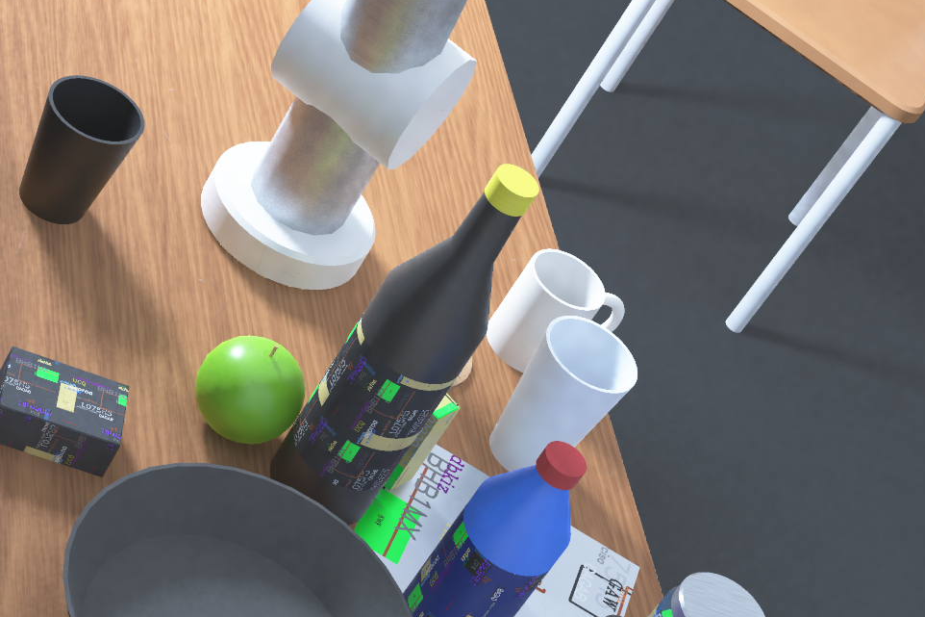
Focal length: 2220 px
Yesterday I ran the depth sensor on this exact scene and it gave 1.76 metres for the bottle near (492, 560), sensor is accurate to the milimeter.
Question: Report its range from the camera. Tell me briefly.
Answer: 1.76 metres, going by the figure you gave.

